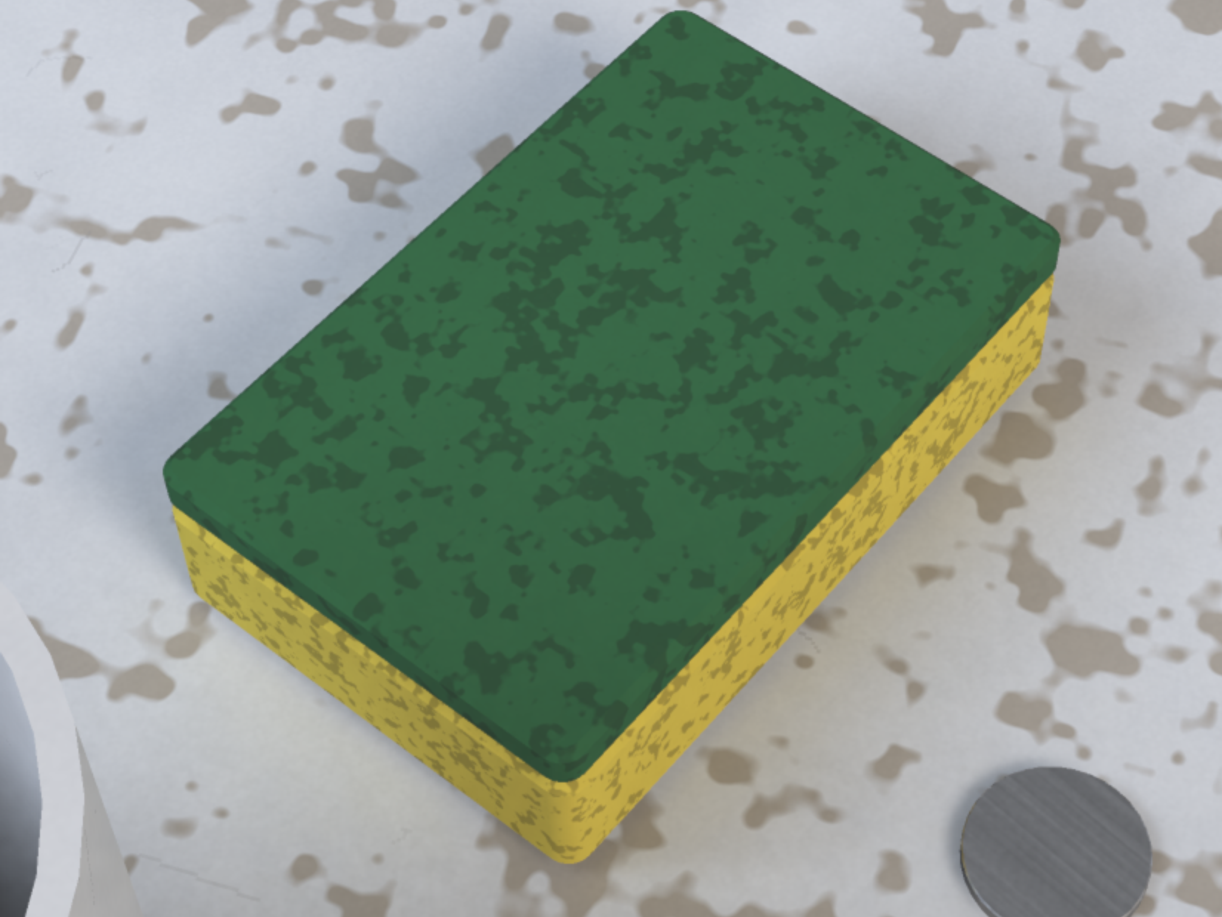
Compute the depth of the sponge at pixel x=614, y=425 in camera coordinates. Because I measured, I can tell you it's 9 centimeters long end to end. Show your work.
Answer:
Actual size ≈ 9.0 cm (from the question)
Edges: (339, 700), (872, 118)
Size in pixels = √((872 - 339)² + (700 - 118)²) = 789 px
Focal length ≈ 2820 px
Depth = focal length × actual size / size in pixels = 2820 × 9.0 / 789 = 32.2 cm
